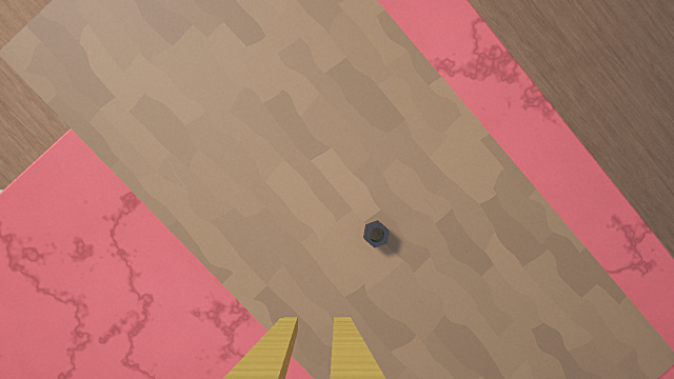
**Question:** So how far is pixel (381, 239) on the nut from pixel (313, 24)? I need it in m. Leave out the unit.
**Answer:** 0.155

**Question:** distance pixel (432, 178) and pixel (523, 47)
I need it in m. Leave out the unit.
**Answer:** 1.078

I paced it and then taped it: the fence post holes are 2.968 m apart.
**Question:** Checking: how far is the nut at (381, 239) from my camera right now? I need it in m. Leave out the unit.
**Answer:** 0.233

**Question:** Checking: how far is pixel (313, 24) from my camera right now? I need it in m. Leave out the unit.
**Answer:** 0.226

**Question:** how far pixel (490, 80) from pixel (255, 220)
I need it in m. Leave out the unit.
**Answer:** 0.194

